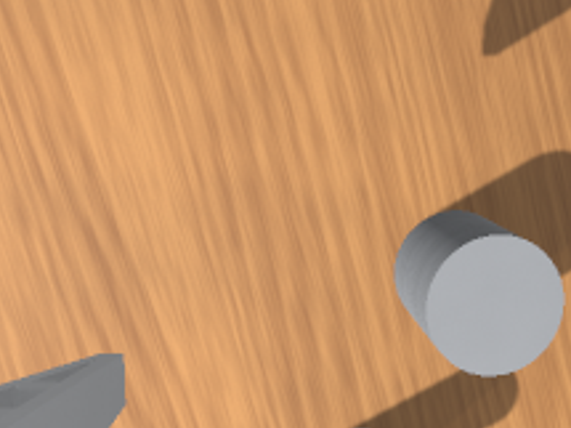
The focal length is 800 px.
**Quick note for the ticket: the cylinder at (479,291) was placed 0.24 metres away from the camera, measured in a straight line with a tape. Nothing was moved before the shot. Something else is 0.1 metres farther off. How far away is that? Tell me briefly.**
That would be 0.34 metres.

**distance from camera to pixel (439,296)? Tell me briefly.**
0.24 metres.

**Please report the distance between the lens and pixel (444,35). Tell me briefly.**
That's 0.28 metres.

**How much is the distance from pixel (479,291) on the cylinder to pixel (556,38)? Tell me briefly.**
0.1 metres

